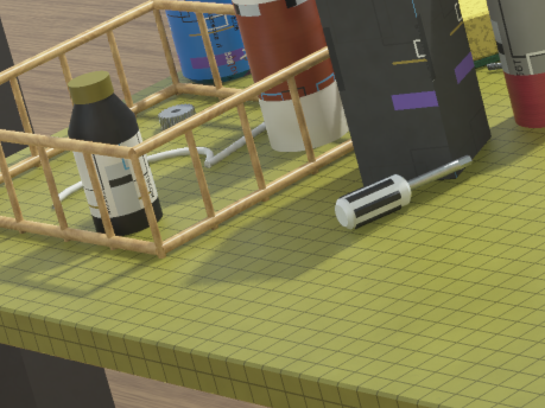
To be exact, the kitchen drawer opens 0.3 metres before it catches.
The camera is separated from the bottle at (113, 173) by 2.1 metres.
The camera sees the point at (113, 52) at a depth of 2.4 metres.
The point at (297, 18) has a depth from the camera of 2.2 metres.
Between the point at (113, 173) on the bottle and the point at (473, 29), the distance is 0.3 metres.
